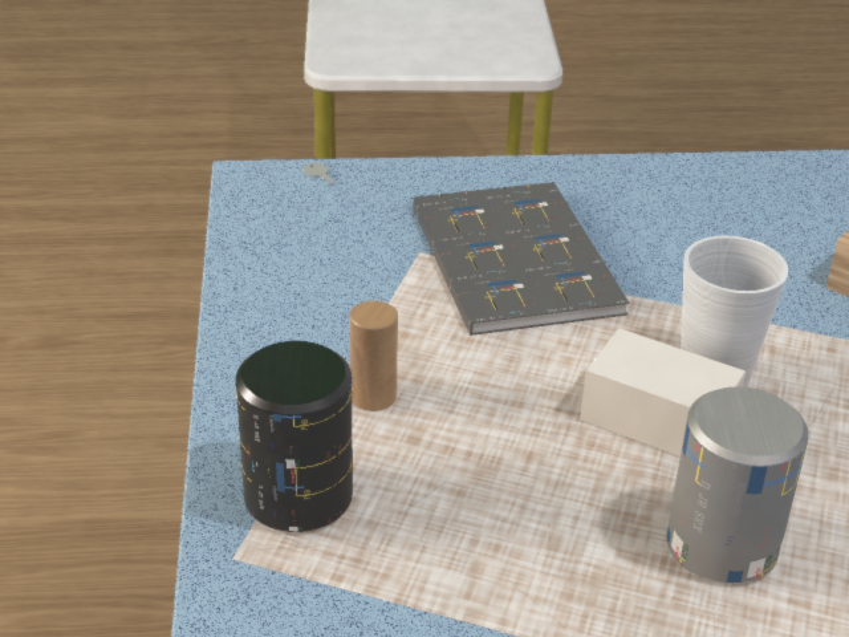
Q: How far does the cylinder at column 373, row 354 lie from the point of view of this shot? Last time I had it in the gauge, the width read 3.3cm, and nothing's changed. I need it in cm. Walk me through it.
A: Actual size = 3.3 cm (as stated)
Opposite edges: (350, 355), (397, 355)
Apparent size = 397 - 350 = 47 px
Focal length ~ 1380 px
Distance from the camera = focal length * actual size / apparent size = 1380 * 3.3 / 47 = 96.9 cm
